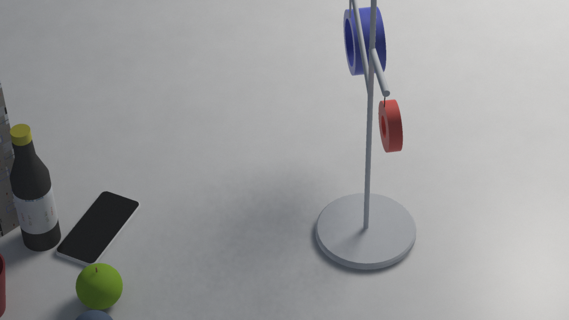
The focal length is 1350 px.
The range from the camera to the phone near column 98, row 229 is 7.1 feet.
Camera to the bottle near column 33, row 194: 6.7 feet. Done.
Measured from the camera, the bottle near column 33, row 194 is 6.7 feet away.
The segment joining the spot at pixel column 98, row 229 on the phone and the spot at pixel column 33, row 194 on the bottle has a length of 0.5 feet.
